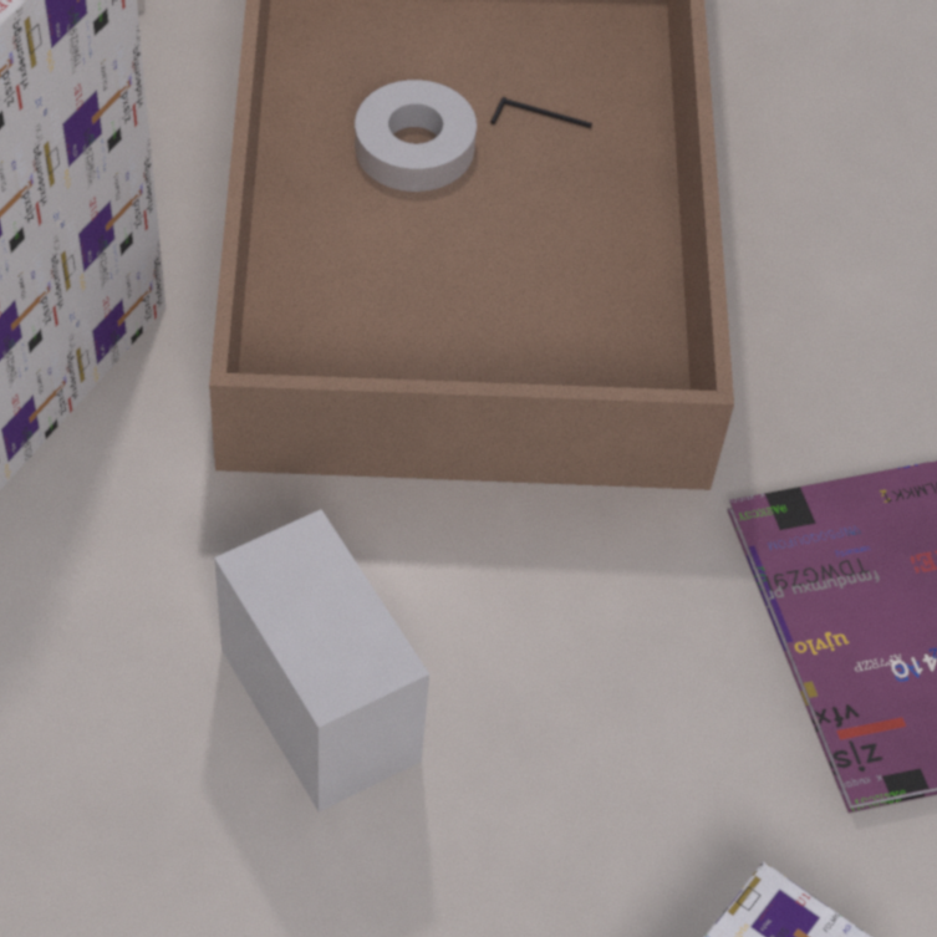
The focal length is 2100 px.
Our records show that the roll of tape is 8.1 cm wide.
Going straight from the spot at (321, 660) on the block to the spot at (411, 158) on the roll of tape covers 44.2 cm.
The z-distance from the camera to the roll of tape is 141.5 cm.
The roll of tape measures 8.1 cm across.
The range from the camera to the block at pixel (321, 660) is 111.8 cm.
